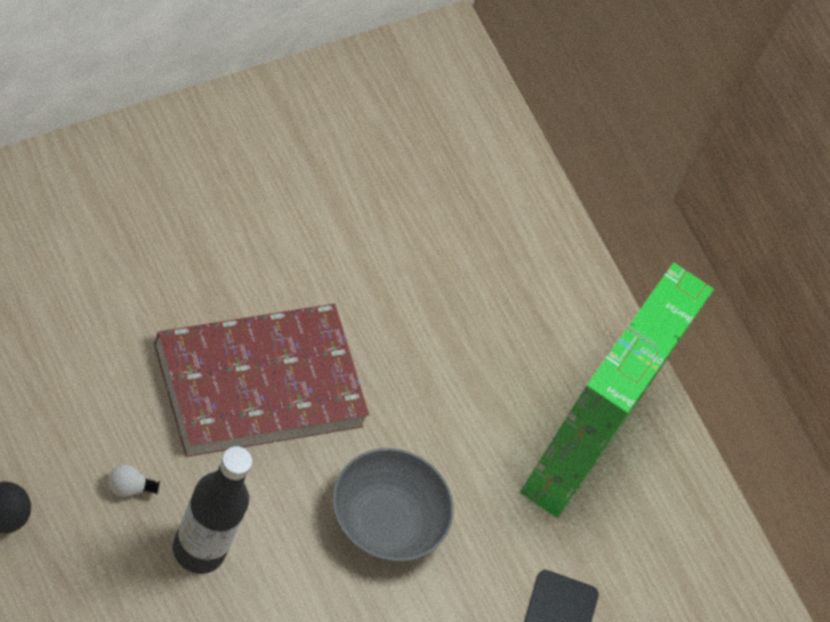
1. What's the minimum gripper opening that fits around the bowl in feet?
0.4
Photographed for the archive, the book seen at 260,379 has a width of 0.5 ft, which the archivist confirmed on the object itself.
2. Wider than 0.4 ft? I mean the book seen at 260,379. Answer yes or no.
yes
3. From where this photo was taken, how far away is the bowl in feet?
12.1
